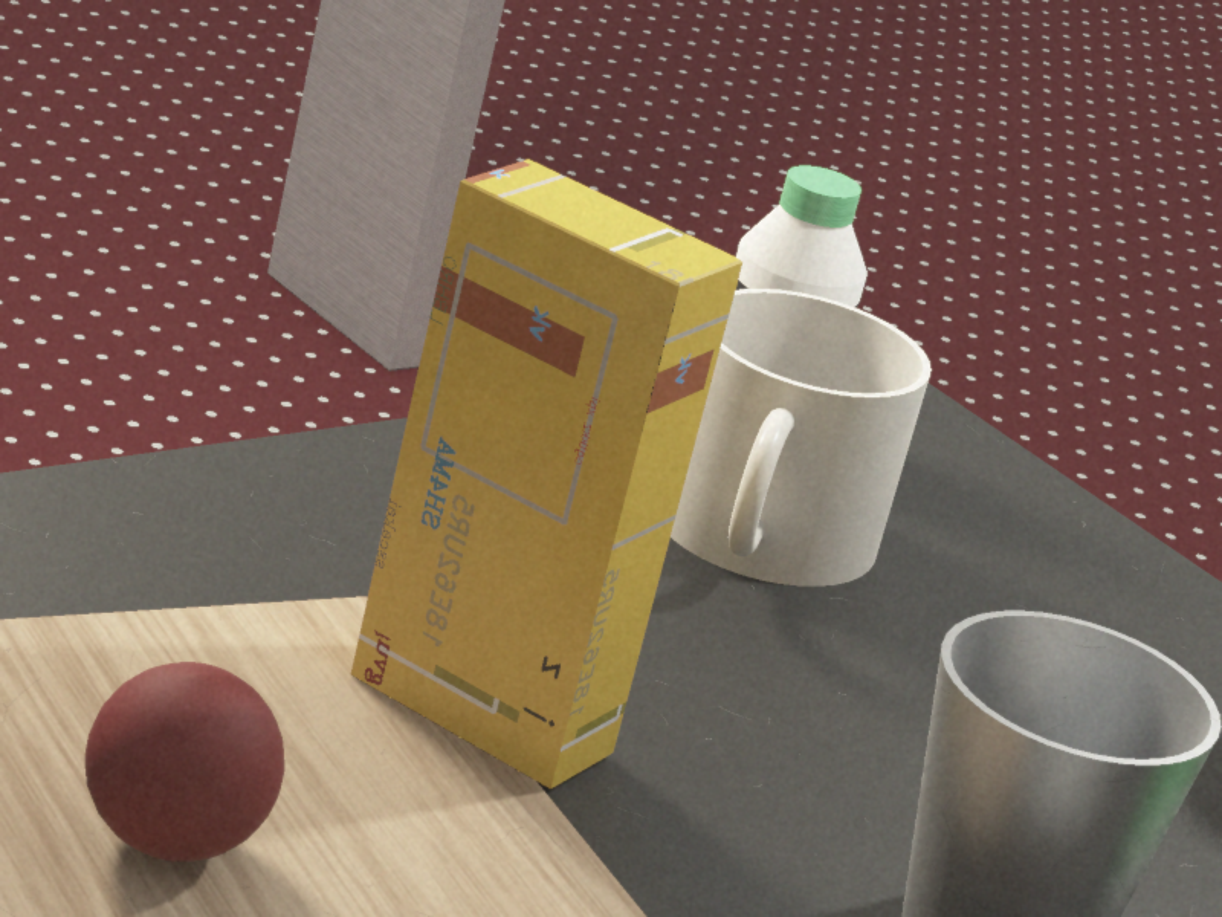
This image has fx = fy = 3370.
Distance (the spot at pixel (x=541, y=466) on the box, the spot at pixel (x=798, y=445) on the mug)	19.8 cm
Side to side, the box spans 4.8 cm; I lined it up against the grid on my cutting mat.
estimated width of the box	4.8 cm
